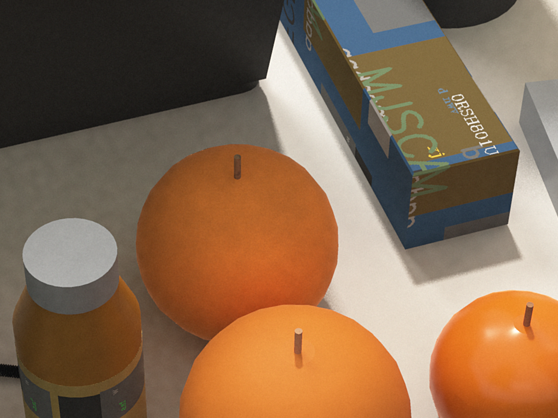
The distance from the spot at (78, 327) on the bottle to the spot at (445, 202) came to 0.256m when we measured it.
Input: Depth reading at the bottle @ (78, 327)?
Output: 0.744m
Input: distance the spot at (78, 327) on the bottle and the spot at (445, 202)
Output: 0.256m
